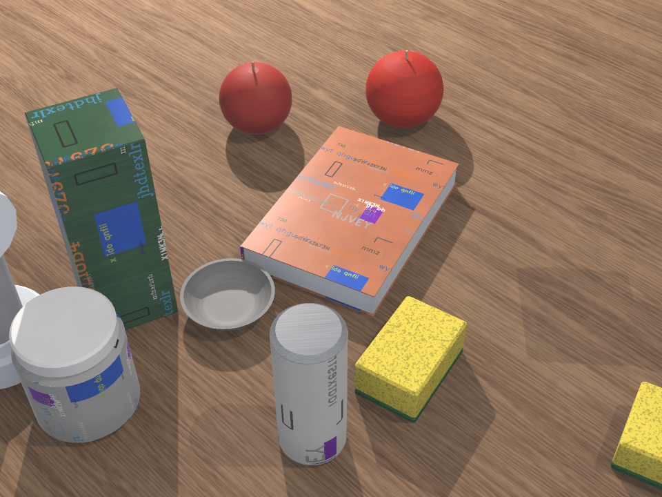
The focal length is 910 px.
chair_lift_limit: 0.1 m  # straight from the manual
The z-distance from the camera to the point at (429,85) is 0.93 m.
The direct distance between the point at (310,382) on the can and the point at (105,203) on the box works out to 0.21 m.
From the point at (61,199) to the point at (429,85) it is 0.42 m.
